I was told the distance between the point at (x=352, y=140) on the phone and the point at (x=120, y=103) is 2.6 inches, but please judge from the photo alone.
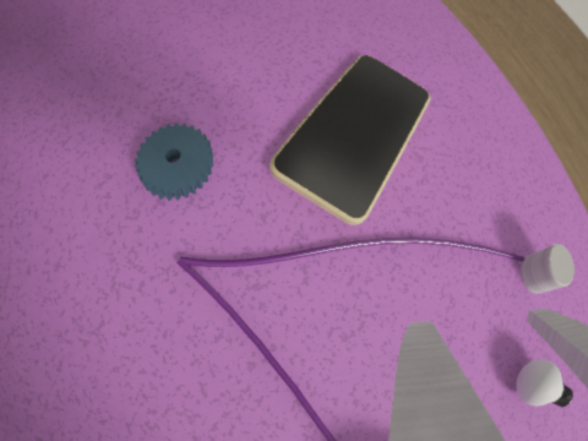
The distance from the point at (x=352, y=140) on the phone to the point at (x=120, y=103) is 6.8 inches.
